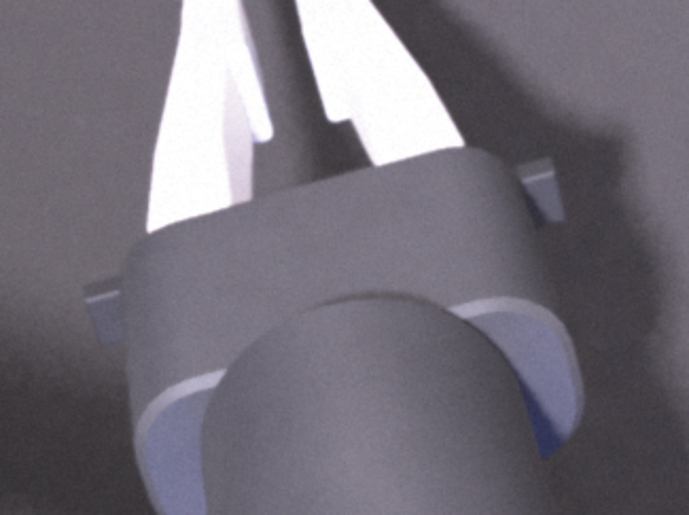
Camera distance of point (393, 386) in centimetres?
Around 45.8 cm

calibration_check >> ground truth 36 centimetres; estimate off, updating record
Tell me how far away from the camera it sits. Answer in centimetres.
36 cm

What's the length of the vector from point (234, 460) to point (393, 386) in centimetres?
Around 2.2 cm

